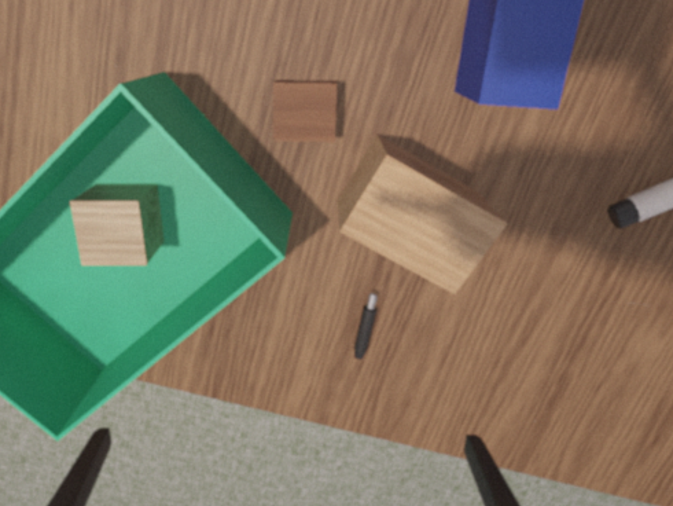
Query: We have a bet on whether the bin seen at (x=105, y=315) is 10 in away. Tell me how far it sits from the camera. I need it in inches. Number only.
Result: 13.8
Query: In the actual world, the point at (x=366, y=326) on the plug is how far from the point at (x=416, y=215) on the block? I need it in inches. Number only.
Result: 4
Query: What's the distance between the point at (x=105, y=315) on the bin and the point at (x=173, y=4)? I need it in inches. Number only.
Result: 7.5
